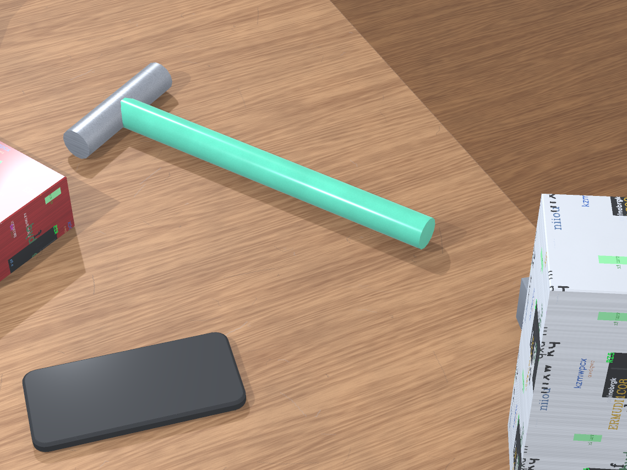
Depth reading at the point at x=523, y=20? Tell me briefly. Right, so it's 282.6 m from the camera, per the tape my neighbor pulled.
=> Roughly 282.6 centimetres. The 282.6 m figure must have the wrong number or unit.
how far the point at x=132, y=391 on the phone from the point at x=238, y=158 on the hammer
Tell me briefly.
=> Roughly 23.5 centimetres in a straight line.
